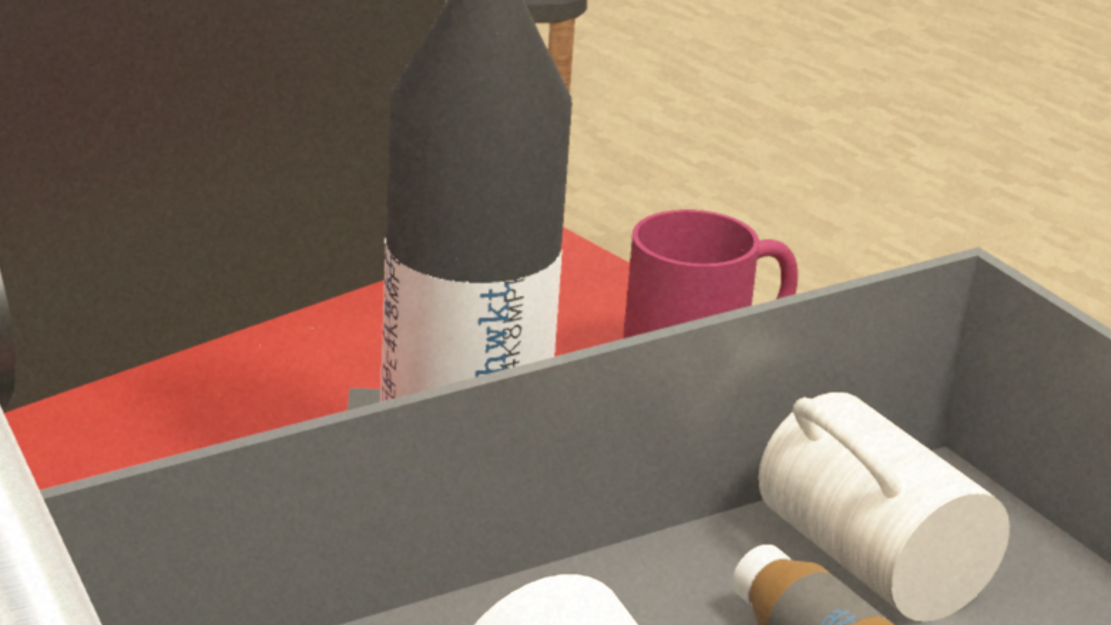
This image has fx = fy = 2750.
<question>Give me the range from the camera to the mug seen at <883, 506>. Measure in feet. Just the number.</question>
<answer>4.4</answer>
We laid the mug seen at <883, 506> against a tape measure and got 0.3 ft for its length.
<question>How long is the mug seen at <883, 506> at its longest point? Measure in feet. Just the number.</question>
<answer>0.3</answer>
